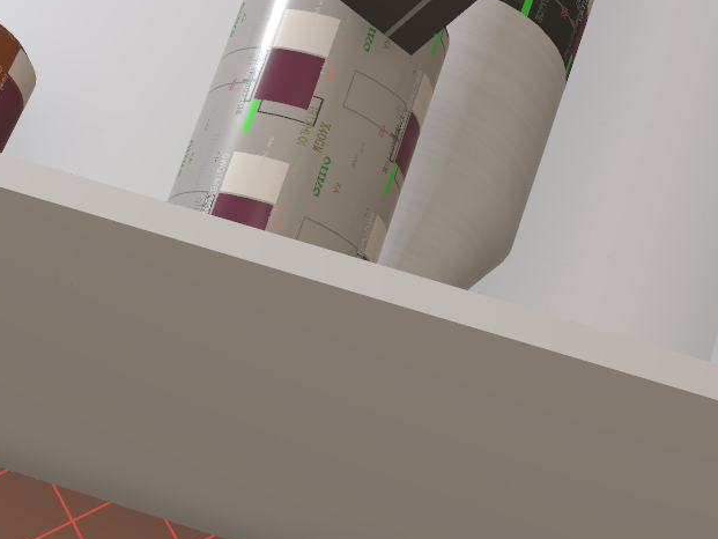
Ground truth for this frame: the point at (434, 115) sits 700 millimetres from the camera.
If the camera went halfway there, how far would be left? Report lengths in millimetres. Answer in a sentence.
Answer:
Going by the figure you gave, it's 350 millimetres.
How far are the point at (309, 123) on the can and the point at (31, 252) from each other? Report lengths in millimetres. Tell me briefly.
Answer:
113 millimetres
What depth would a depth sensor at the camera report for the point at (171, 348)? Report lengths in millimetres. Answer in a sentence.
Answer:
That's 581 millimetres.
